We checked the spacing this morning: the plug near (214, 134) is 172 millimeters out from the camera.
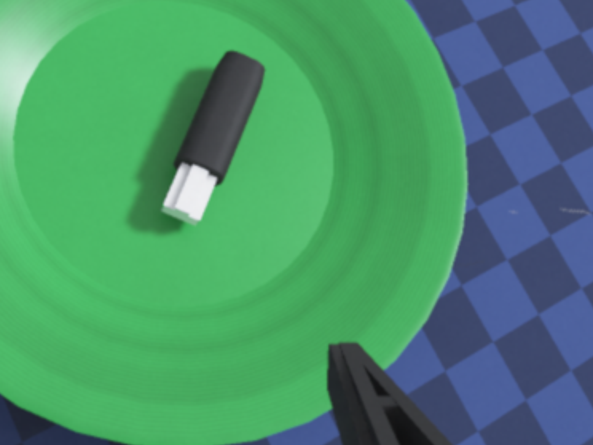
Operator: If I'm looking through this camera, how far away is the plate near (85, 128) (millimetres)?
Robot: 174
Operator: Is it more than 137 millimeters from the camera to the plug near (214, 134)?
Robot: yes
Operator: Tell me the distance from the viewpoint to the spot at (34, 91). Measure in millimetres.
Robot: 172
